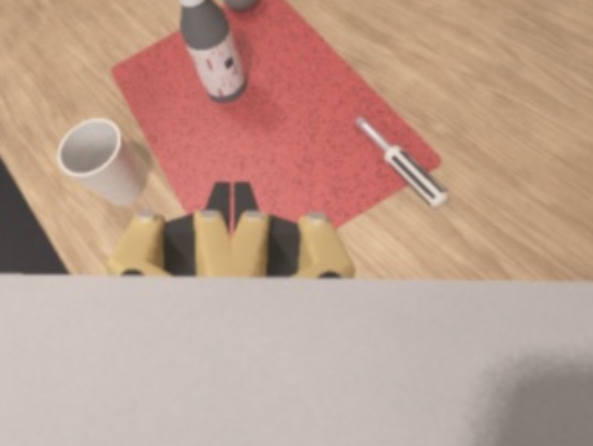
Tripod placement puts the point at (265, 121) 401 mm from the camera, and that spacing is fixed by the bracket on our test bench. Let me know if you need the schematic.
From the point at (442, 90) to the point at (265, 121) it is 147 mm.
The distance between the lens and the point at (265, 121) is 401 mm.
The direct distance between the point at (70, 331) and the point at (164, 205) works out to 347 mm.
